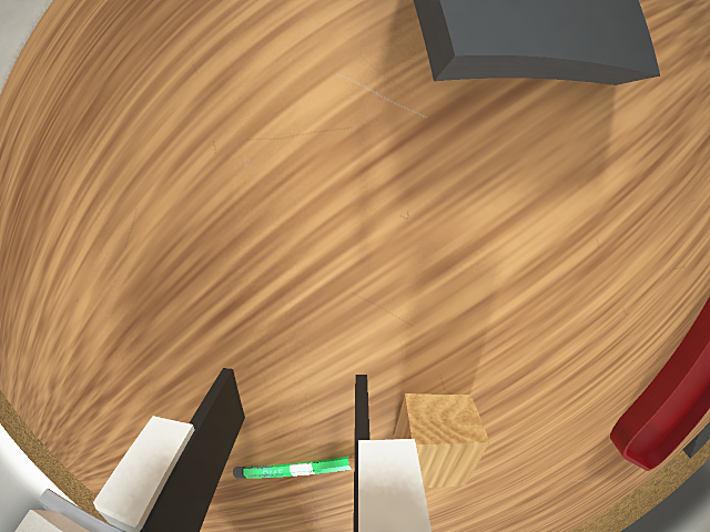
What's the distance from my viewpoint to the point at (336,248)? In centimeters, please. Its depth is about 11.4 cm.
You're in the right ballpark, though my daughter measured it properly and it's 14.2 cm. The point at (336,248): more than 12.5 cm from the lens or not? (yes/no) Yes
